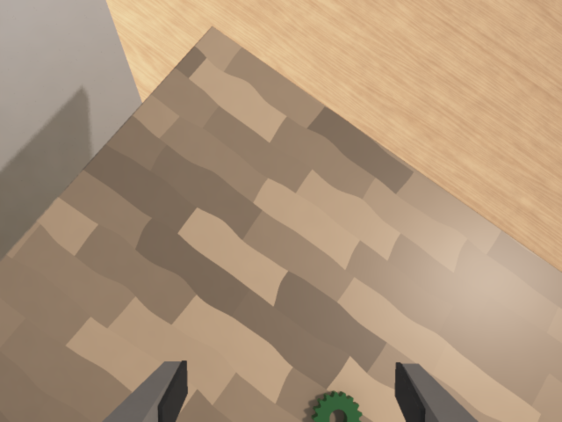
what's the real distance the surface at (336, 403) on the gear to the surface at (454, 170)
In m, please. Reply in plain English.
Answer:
Looks like 1.257 meters.
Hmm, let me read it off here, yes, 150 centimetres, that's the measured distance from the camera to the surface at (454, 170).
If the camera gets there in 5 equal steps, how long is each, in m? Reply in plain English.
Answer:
Going by the figure you gave, it's 0.3 meters.
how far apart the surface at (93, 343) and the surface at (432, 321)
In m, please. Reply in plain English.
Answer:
Straight line: 0.312 meters.
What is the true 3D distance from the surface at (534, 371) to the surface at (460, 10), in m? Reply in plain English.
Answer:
I get 1.566 meters.
